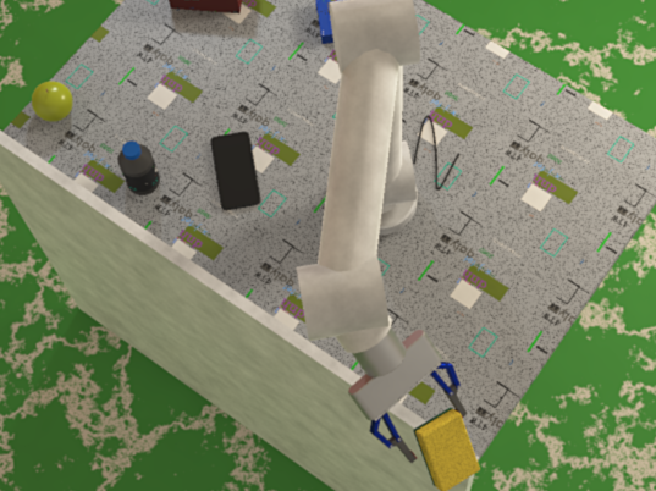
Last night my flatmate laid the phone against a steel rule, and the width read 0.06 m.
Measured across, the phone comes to 0.06 m.
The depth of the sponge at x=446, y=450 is 1.73 m.
